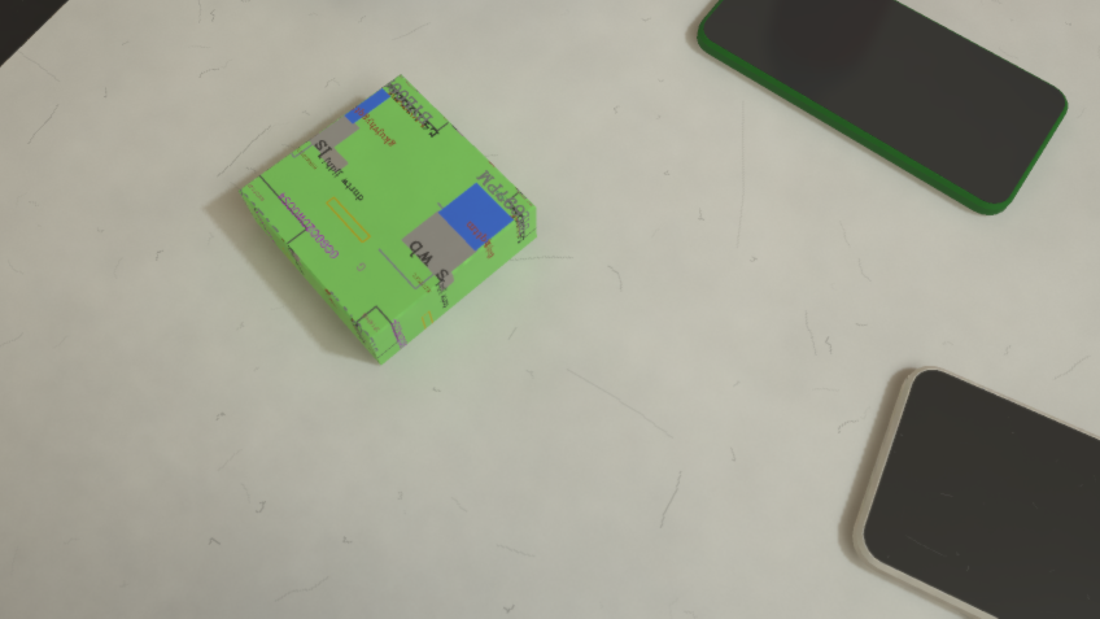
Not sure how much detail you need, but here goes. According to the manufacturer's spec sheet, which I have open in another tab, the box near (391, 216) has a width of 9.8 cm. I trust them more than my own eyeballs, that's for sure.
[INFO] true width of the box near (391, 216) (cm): 9.8
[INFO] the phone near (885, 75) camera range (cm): 52.2
